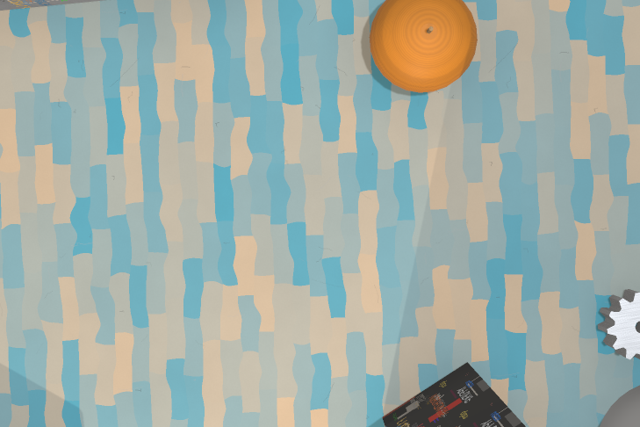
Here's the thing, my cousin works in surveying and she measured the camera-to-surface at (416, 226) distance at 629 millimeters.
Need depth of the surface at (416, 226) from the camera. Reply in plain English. Depth: 629 millimeters.
